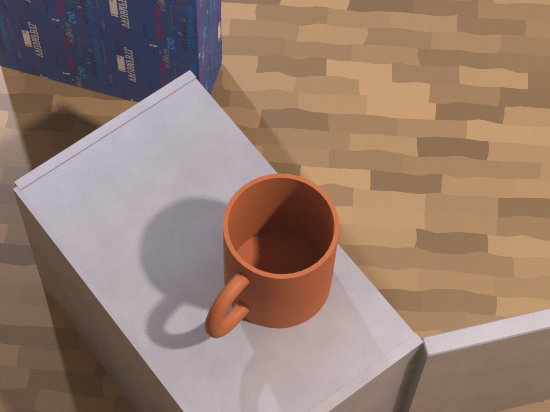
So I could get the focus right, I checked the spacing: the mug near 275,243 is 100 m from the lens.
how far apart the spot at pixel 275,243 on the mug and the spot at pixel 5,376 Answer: 27.6 centimetres
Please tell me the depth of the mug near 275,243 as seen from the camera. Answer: That 100 m doesn't fit this picture. I'd estimate 99.6 centimetres.
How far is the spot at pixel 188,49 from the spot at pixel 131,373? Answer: 26.5 centimetres
